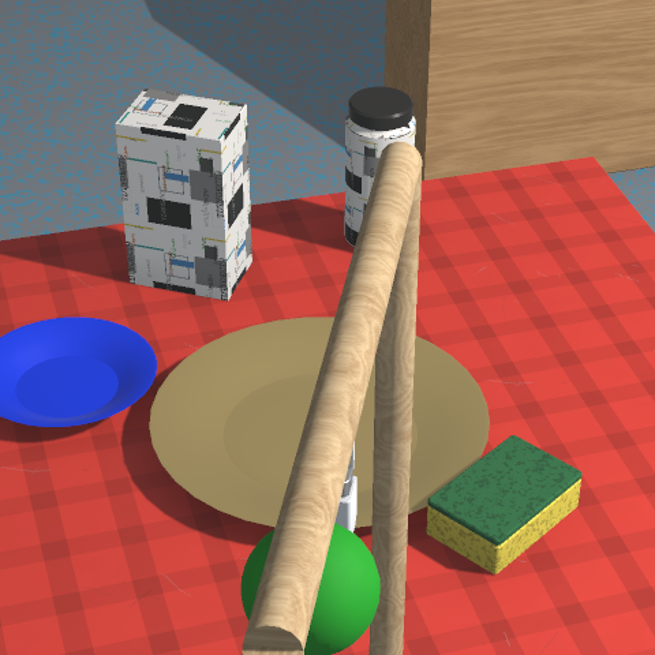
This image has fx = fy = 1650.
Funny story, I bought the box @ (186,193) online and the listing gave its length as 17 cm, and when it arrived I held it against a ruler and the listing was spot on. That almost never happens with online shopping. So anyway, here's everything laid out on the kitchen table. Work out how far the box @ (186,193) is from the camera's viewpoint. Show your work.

True size = 17.0 cm (as stated)
Endpoints: (180, 94), (187, 292)
Apparent size = sqrt((187 - 180)^2 + (292 - 94)^2) = 198 px
Distance from the camera = focal length * true size / apparent size = 1650 * 17.0 / 198 = 141.7 cm
